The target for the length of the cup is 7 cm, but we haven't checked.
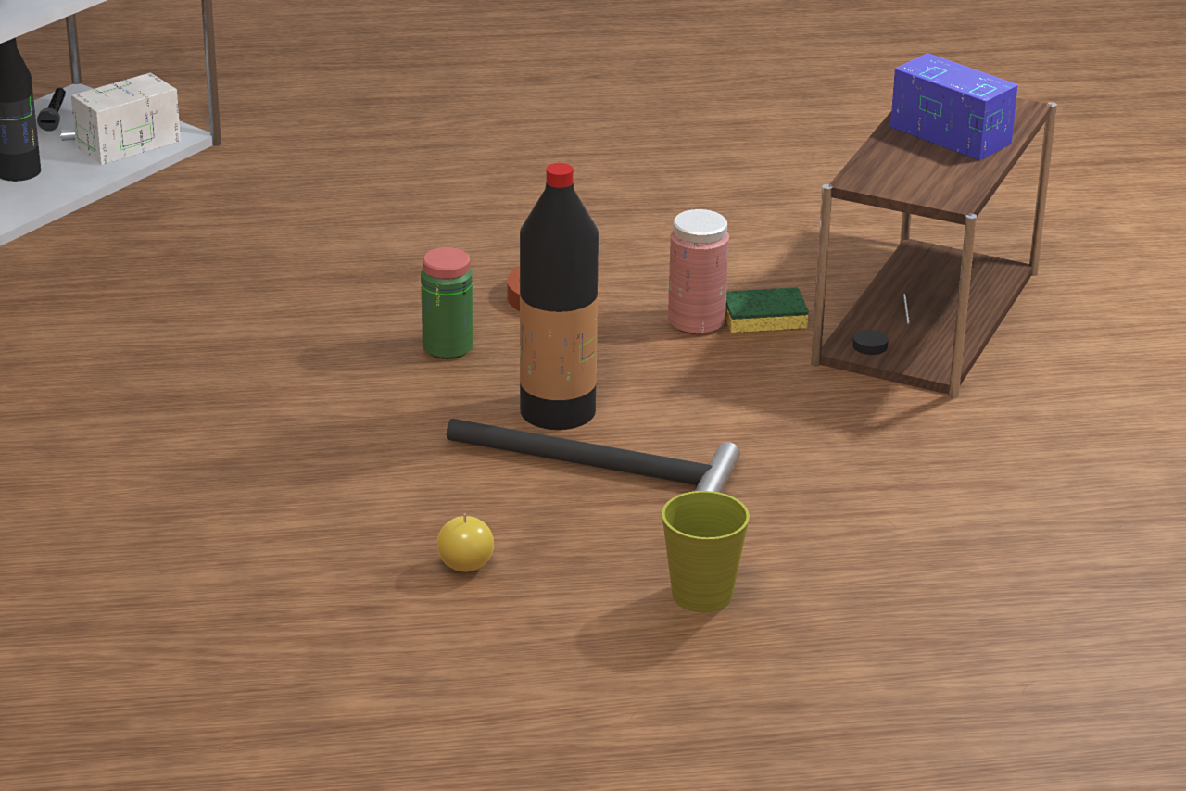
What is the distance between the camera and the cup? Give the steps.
Actual span ≈ 12.5 cm
Edges: (705, 491), (705, 611)
Span in pixels = 611 - 491 = 120 px
Focal length ≈ 2610 px
Depth = focal length · actual span / span in pixels = 2610 · 12.5 / 120 = 271.9 cm
